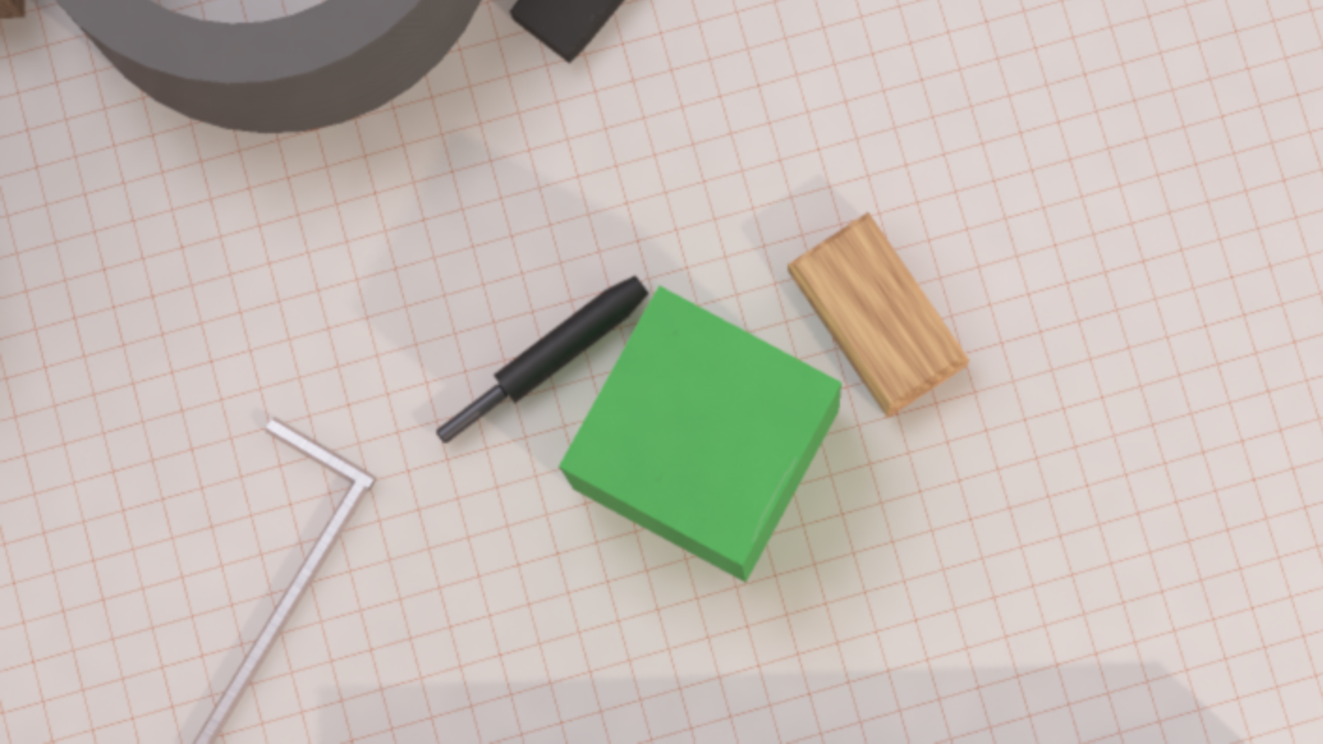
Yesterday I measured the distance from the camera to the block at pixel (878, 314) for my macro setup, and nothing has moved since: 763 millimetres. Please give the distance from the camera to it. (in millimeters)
It's 763 millimetres away.

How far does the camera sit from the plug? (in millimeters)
766 millimetres from the camera.

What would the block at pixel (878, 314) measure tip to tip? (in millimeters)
It's 45 millimetres long.

